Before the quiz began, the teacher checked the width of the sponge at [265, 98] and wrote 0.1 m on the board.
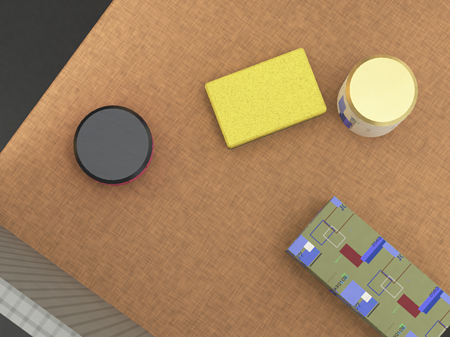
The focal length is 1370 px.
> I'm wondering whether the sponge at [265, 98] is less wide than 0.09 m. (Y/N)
N
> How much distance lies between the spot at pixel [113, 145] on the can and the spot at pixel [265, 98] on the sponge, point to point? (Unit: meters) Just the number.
0.23
